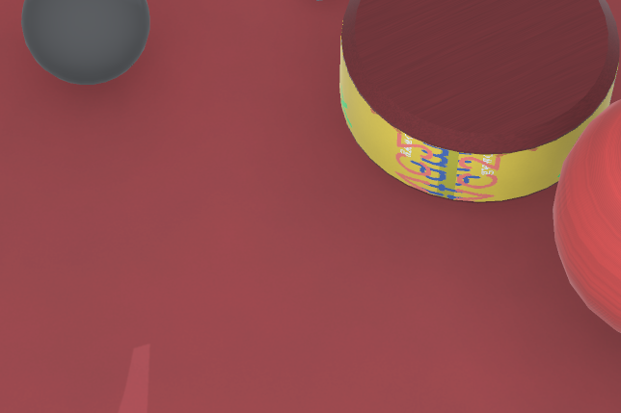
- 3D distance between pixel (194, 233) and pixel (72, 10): 7.7 cm
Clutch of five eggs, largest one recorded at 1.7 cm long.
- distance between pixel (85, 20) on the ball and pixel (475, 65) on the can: 11.9 cm
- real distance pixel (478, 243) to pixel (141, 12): 12.6 cm
